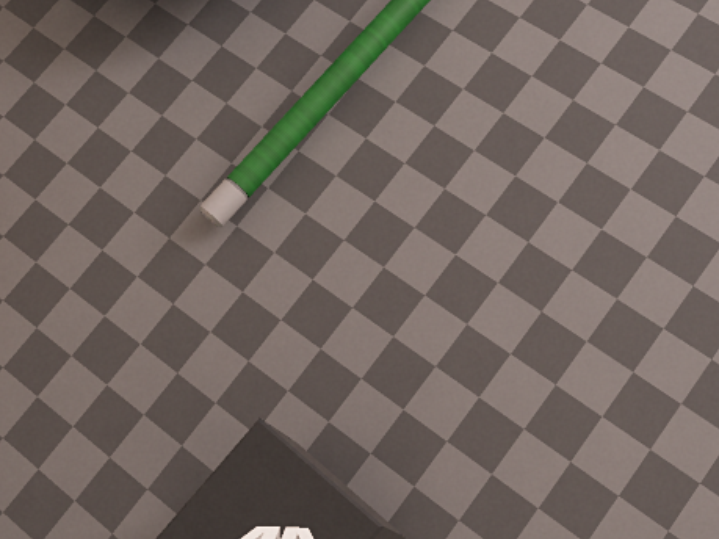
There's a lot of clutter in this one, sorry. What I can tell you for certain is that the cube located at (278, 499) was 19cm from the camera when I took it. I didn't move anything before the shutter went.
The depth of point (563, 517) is 21.1cm.
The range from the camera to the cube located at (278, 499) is 19cm.
